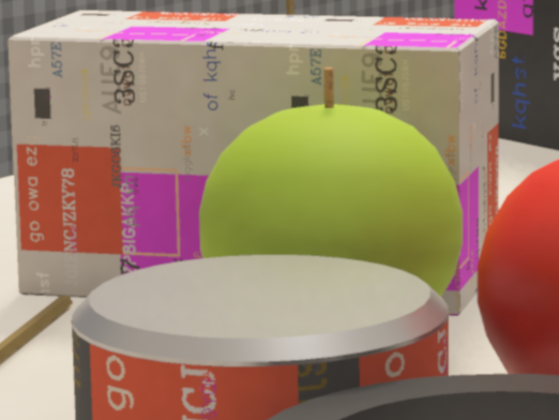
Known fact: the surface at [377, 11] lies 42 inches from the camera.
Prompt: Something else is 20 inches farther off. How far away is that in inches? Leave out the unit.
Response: 62

